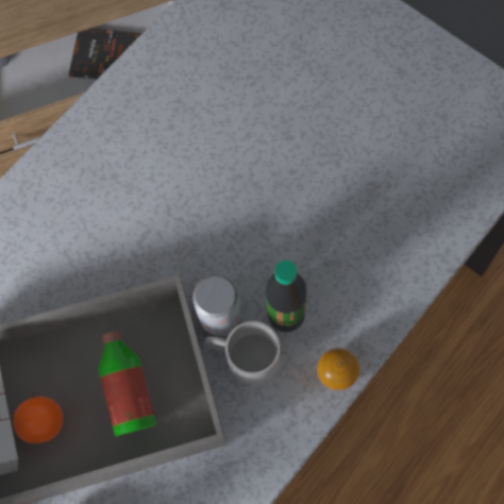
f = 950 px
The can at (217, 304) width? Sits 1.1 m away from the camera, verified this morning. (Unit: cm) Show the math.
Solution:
Distance = 110.0 cm (from the question)
Opposite edges: (197, 312), (237, 298)
Size in pixels = √((237 − 197)² + (312 − 298)²) = 42 px
Physical size = distance × size in pixels ÷ focal length = 110.0 × 42 ÷ 950 = 4.9 cm
